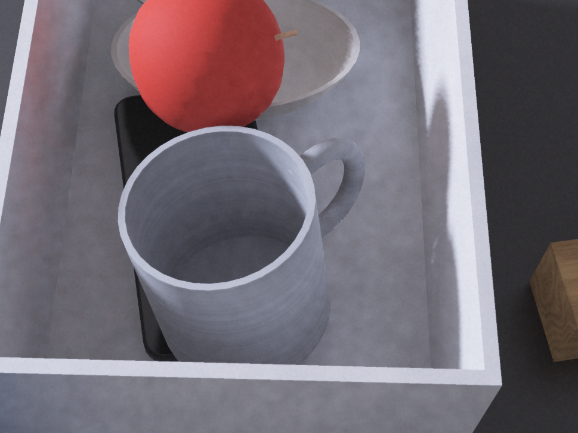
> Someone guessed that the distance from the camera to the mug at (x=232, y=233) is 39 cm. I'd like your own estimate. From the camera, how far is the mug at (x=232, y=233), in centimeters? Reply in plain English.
Depth: 52.3 cm.
